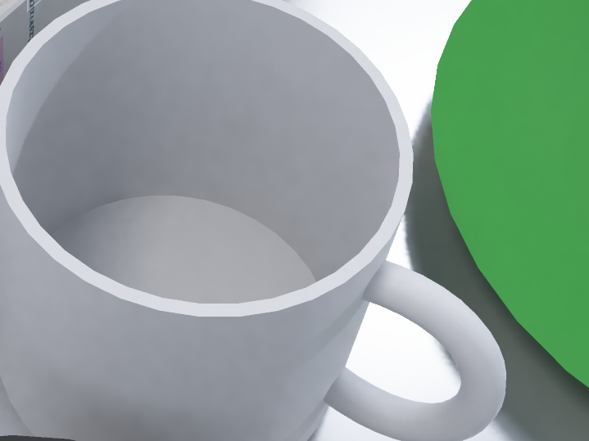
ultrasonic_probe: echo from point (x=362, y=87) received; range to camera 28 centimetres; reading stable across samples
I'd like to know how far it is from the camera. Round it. The camera is 28 centimetres from point (x=362, y=87).
